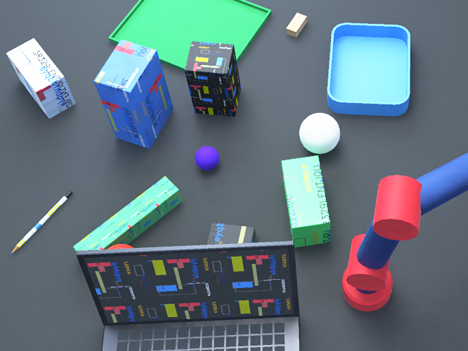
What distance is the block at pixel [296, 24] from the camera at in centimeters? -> Around 168 centimetres
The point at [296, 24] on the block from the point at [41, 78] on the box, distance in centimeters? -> Around 49 centimetres
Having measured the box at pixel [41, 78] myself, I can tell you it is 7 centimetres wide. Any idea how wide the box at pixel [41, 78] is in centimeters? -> 7 centimetres
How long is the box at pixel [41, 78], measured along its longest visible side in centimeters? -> Around 15 centimetres
